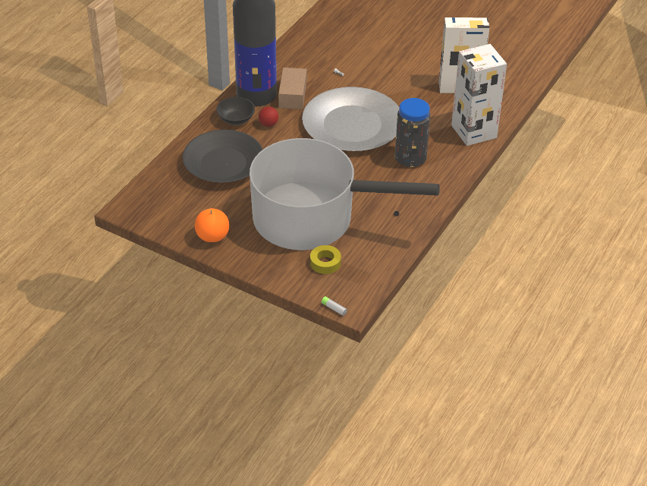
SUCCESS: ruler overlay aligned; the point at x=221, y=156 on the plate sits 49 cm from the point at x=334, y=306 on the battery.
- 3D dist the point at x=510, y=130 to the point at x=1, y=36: 218 cm
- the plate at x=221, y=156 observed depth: 276 cm
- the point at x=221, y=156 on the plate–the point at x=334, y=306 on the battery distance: 49 cm
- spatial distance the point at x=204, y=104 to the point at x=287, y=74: 128 cm
